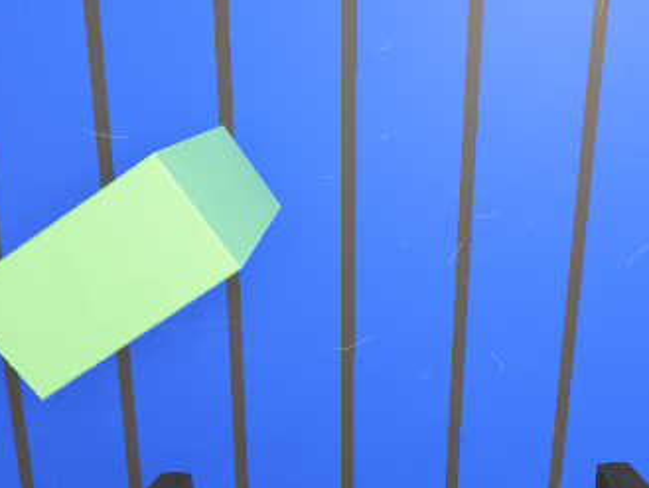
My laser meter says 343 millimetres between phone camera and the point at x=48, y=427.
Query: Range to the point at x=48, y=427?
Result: 343 millimetres.
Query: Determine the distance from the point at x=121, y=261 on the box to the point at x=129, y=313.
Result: About 16 millimetres.
